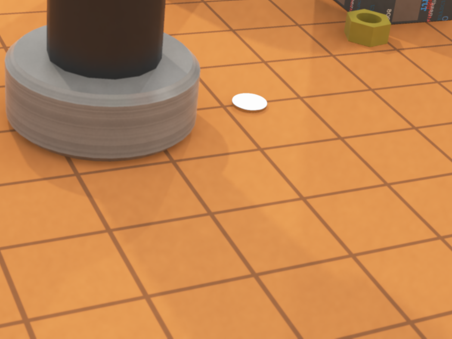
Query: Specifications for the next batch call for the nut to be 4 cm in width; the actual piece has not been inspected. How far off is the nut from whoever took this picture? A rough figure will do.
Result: 62 cm
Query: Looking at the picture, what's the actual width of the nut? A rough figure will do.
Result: 3 cm
